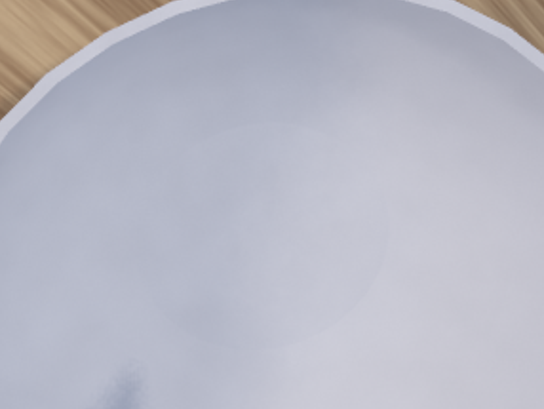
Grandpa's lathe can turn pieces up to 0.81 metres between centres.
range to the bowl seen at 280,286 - 0.311 metres
